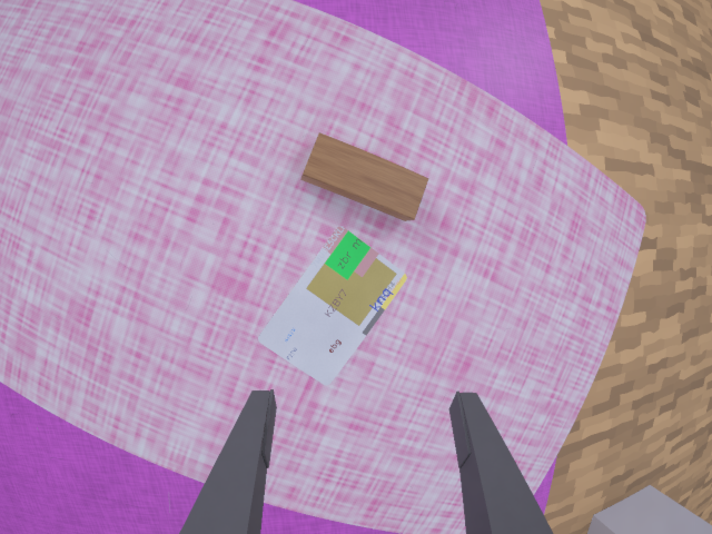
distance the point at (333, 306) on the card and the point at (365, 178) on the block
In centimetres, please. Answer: 7.8
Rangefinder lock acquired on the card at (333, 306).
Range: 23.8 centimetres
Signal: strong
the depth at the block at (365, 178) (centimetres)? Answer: 21.8
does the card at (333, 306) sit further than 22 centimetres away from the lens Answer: Yep
